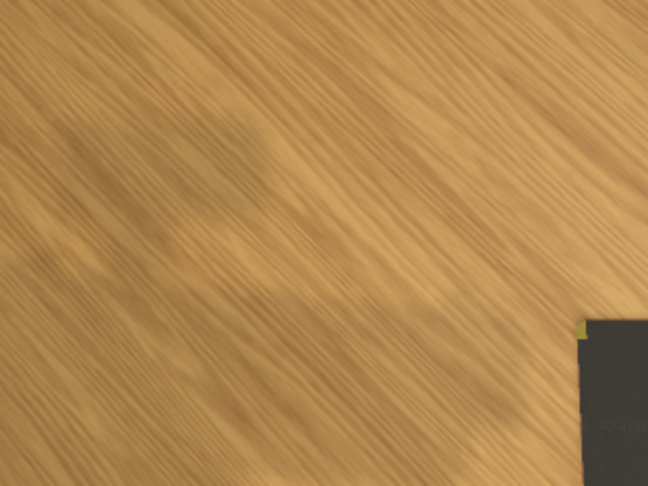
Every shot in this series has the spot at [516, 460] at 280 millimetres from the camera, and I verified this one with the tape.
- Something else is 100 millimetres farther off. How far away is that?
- 380 millimetres.
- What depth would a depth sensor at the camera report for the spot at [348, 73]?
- 284 millimetres.
